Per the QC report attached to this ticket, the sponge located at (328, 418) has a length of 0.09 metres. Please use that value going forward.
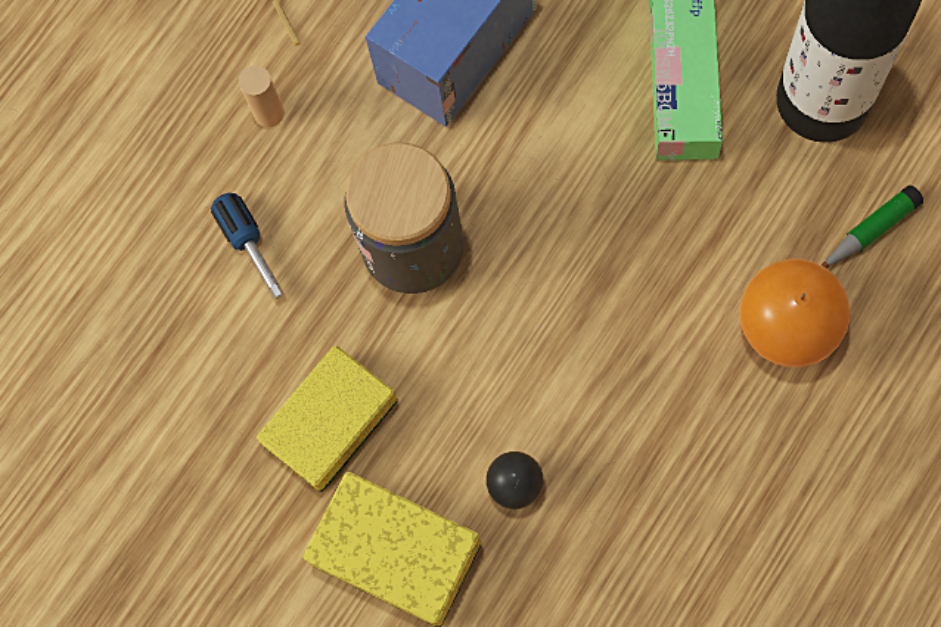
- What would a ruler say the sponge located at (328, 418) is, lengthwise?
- 0.09 metres
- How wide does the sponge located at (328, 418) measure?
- 0.063 metres
